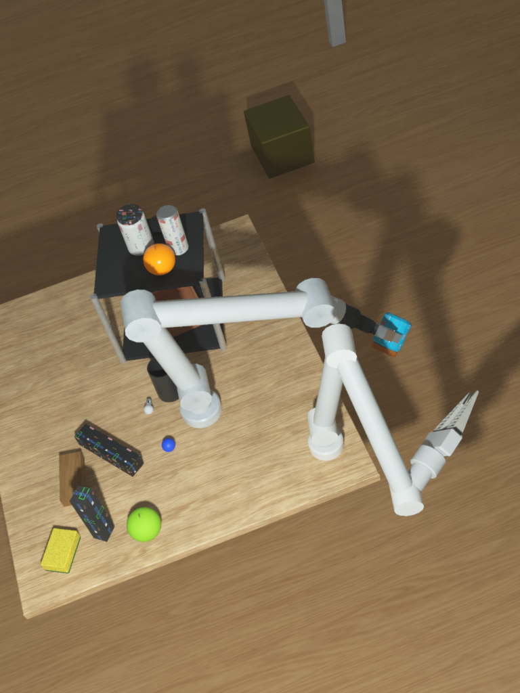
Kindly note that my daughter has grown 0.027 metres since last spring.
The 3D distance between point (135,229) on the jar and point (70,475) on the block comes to 0.6 metres.
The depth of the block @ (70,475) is 2.4 metres.
